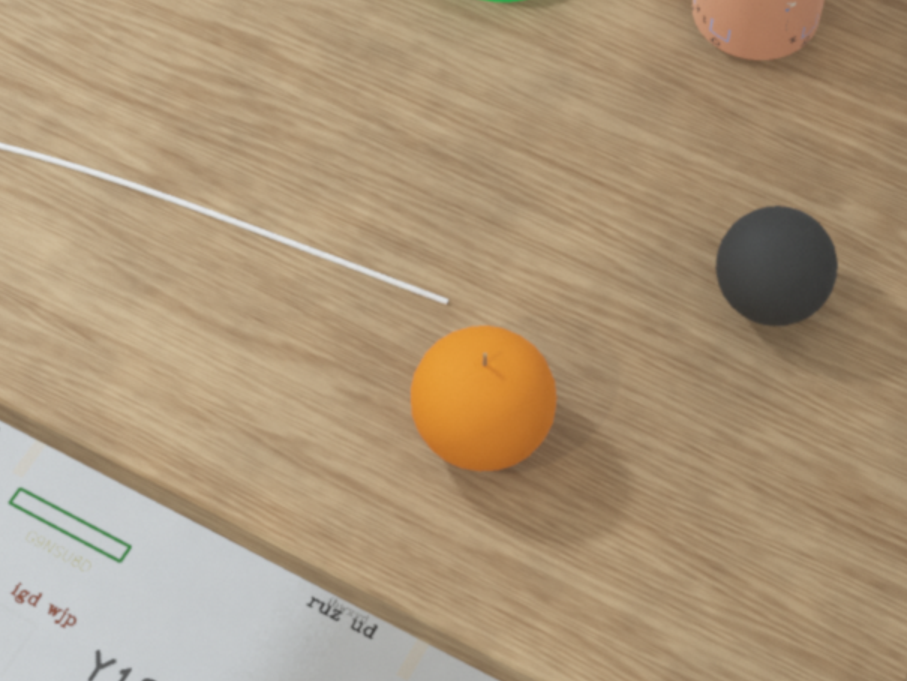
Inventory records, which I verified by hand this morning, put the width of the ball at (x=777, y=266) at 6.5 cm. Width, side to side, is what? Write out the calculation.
True size ≈ 6.5 cm (your figure)
Answer: 6.5 cm
